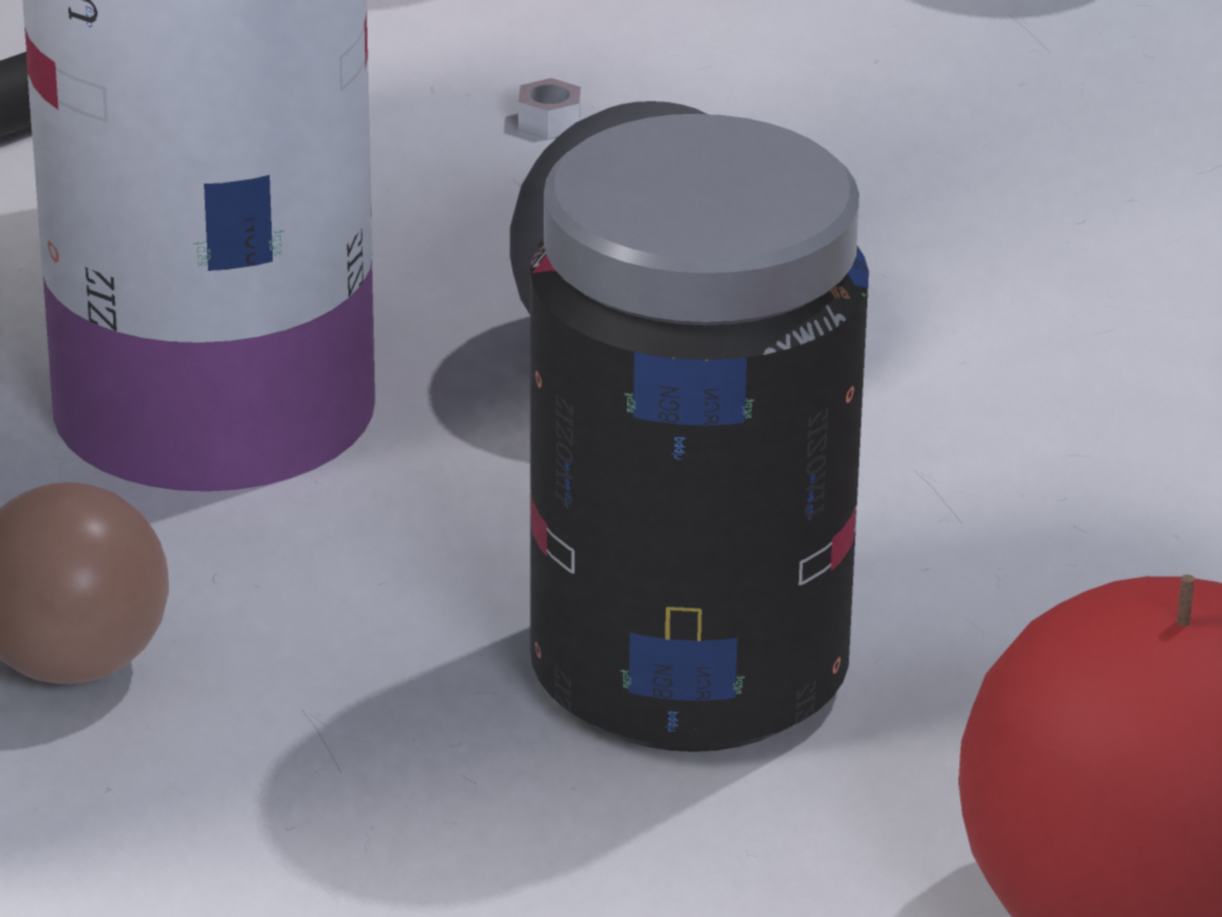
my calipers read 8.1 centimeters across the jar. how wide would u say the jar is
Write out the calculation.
True size = 8.1 cm (from the question)
So the width is 8.1 cm.
